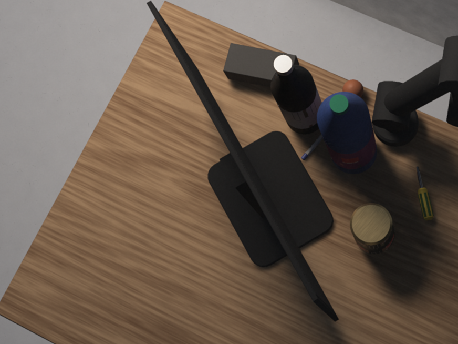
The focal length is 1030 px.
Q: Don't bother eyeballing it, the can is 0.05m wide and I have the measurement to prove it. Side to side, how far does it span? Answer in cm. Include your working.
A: True size = 5.0 cm (as stated)
So the width is 5.0 cm.
